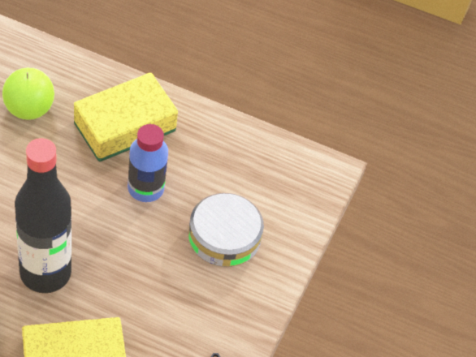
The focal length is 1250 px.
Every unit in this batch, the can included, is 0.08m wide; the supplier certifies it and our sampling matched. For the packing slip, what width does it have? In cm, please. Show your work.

Actual size ≈ 8.0 cm (your figure)
No estimate is needed, so the answer is 8.0 cm.
